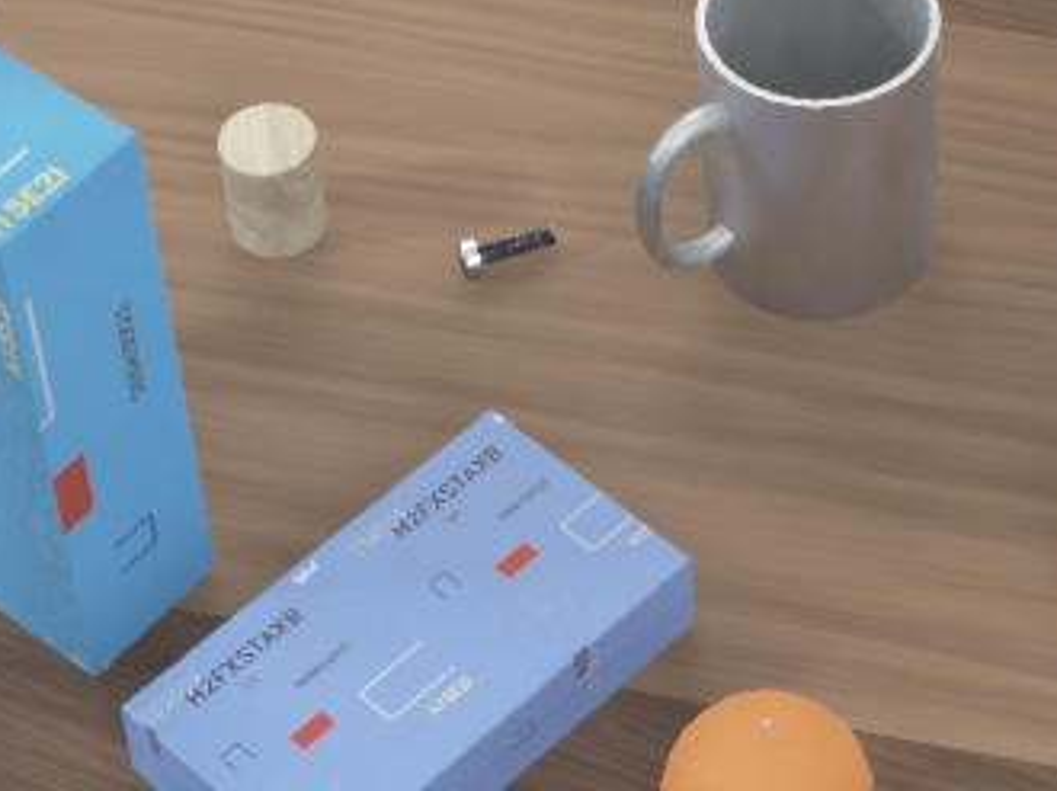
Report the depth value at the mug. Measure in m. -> 1.42
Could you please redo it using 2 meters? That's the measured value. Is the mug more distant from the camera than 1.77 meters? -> yes
